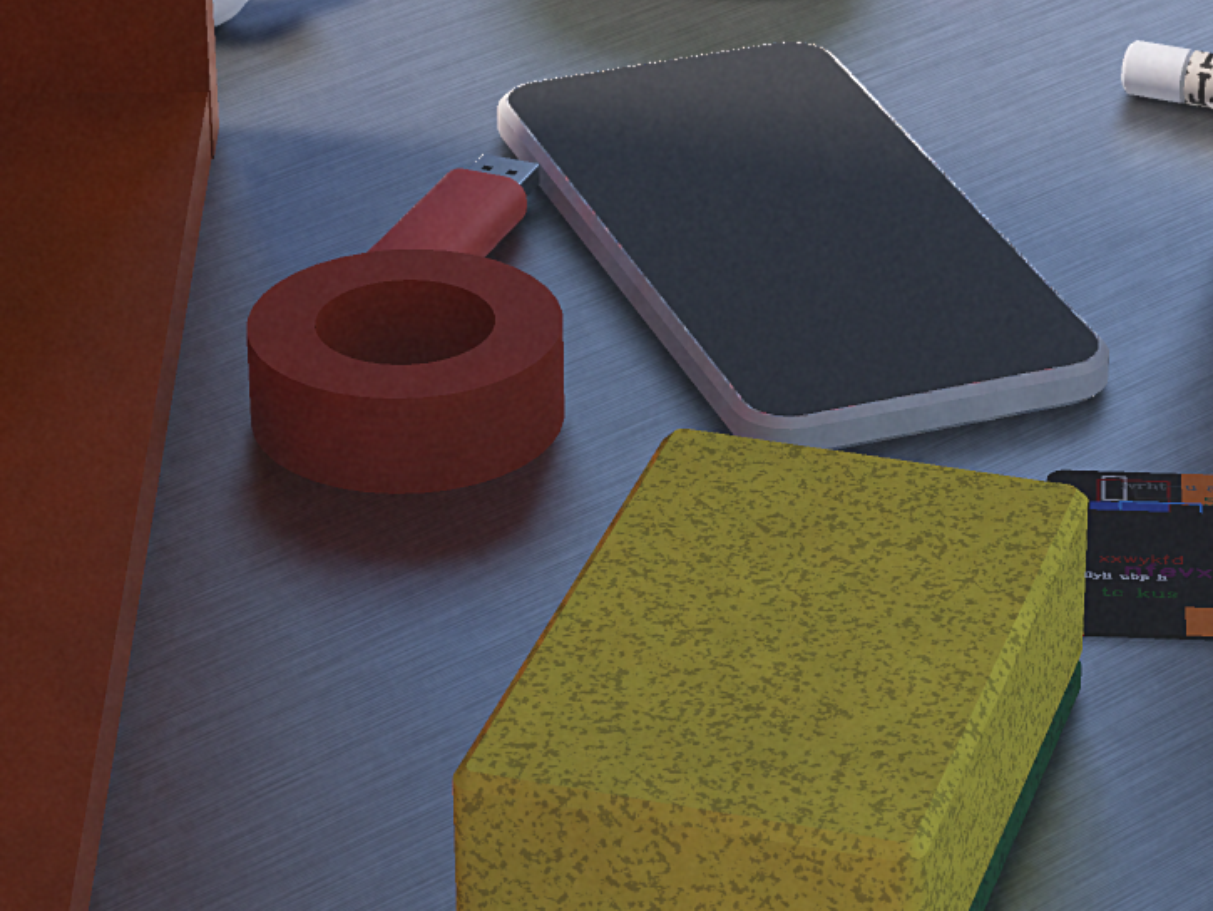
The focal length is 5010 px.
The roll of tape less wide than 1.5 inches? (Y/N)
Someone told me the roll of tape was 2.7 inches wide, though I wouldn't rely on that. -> N
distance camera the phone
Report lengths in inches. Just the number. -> 37
